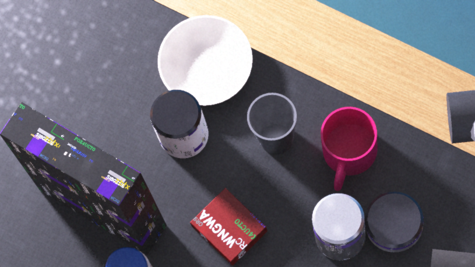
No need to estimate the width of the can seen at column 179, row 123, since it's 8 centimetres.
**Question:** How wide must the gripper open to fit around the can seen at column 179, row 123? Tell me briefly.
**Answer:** 8 centimetres wide.

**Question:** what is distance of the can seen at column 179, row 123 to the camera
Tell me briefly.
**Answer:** Depth: 296 centimetres.

